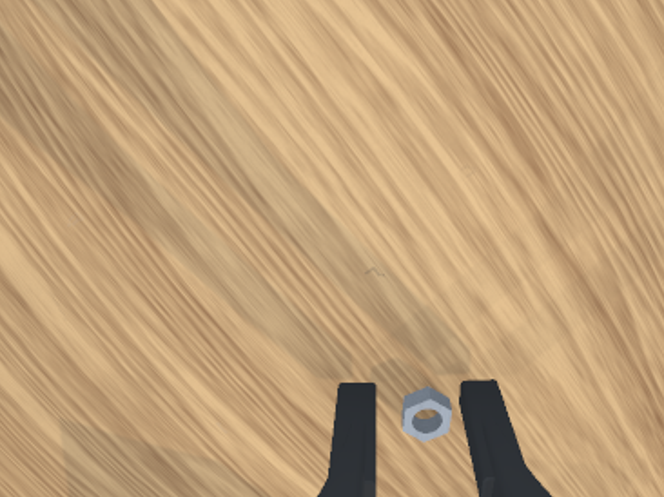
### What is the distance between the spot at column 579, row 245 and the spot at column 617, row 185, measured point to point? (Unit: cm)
1.9 cm

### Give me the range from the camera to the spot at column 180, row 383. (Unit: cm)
15.3 cm

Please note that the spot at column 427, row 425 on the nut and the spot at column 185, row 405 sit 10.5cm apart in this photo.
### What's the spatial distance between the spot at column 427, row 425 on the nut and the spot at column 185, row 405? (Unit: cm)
10.5 cm

